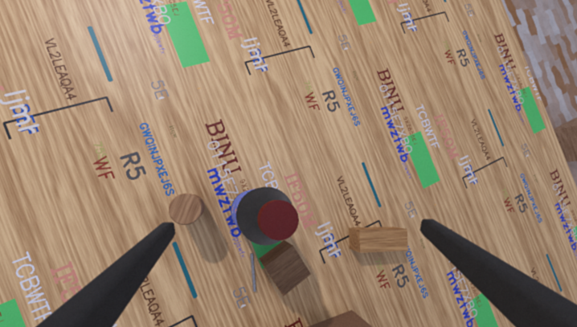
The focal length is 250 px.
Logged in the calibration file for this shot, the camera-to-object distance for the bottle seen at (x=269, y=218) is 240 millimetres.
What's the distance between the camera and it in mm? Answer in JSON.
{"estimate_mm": 240}

